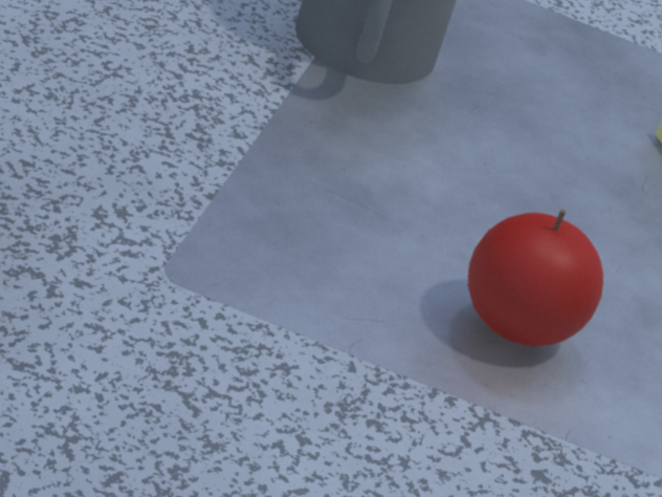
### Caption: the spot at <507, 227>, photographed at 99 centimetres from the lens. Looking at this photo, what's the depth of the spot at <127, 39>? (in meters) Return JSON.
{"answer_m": 1.174}

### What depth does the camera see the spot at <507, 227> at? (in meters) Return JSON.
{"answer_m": 0.99}

